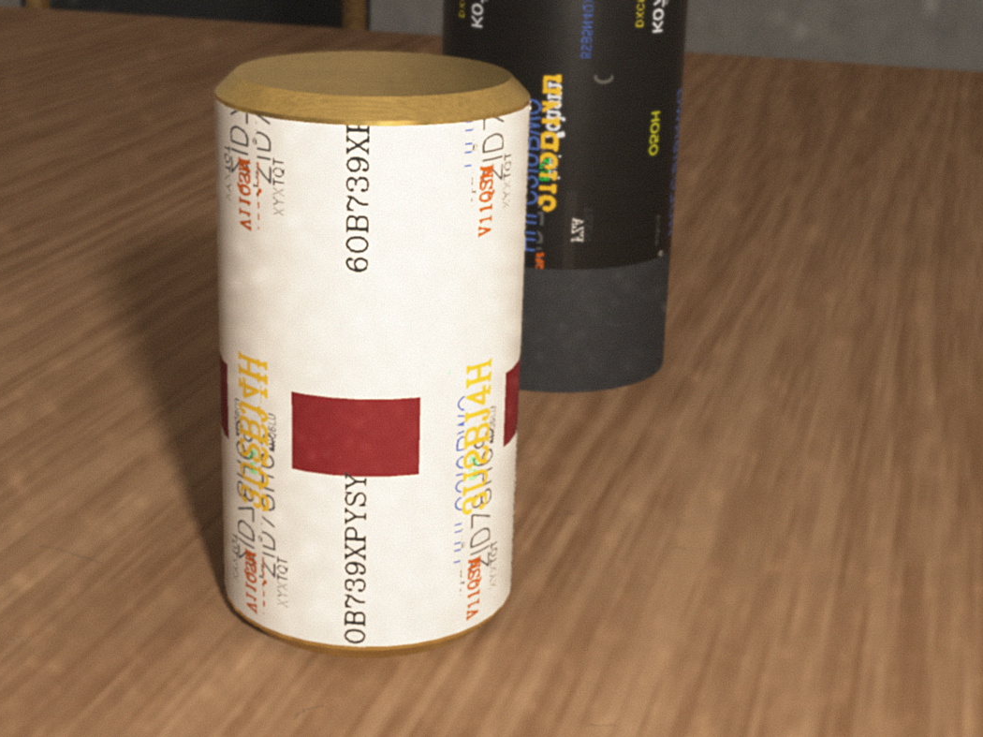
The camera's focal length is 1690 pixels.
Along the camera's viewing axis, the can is 13 inches out.
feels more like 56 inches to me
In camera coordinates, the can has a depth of 13 inches.
